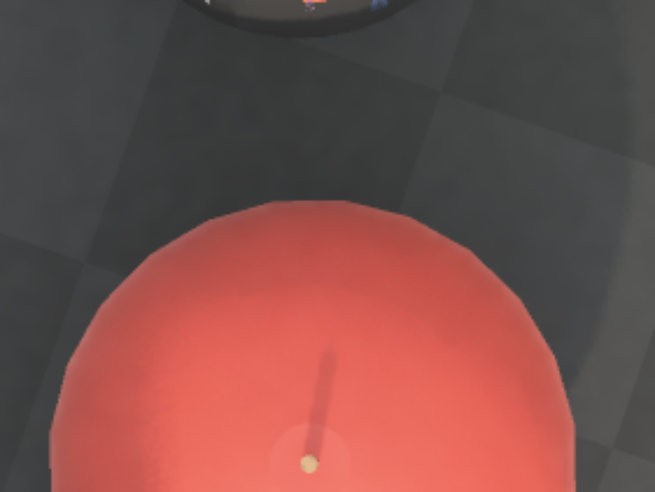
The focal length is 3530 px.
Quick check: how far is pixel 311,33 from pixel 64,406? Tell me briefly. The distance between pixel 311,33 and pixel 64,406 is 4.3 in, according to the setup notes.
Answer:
Straight line: 4.3 in.
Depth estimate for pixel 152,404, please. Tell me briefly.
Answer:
The depth is 27.6 in.
